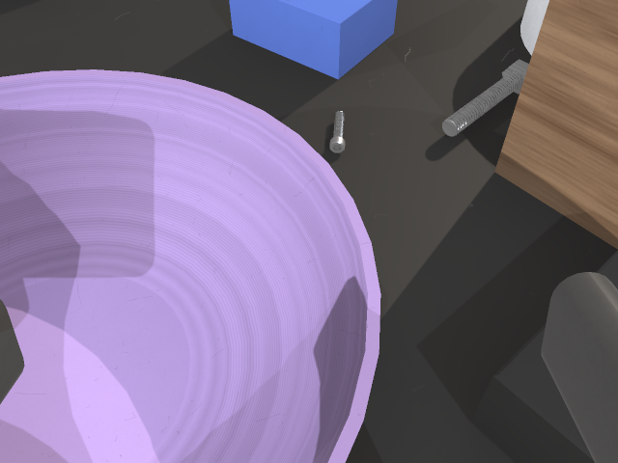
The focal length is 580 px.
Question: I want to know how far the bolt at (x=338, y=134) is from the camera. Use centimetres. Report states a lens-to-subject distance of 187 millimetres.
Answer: 18.7

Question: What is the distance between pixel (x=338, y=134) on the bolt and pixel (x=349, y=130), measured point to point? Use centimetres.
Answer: 0.9

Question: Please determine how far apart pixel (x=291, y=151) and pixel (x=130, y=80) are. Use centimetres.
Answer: 4.9

